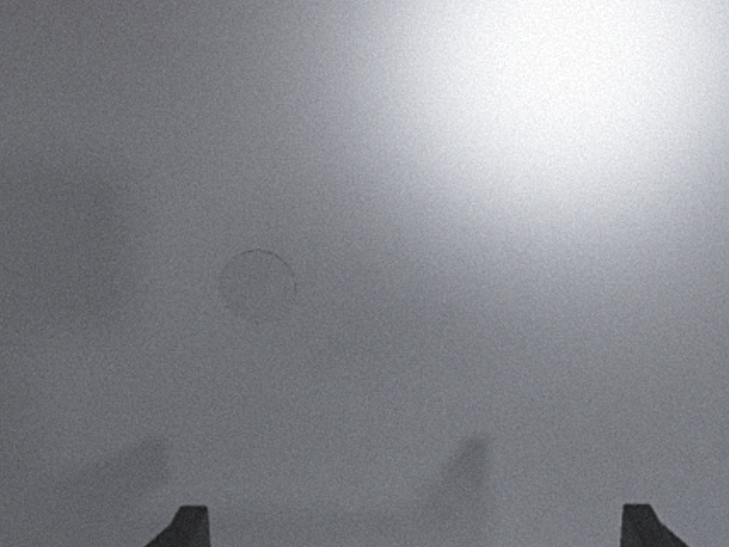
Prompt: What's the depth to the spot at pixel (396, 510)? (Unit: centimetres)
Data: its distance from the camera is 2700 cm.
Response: 2700 cm can't be right. It looks like about 29.3 cm.

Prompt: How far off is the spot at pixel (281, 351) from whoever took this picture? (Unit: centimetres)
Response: Looks like 28.3 cm.

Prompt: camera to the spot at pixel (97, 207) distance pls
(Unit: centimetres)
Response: I'd say 27.7 cm.

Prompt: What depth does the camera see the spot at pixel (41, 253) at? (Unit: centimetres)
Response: It's roughly 28.1 cm from the lens.

